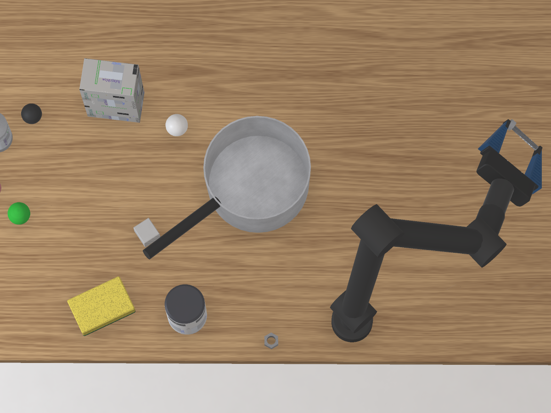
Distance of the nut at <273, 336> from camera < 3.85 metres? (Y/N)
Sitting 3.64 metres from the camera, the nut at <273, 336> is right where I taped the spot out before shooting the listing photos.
Y
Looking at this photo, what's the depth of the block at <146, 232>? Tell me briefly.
It's 3.67 metres away.
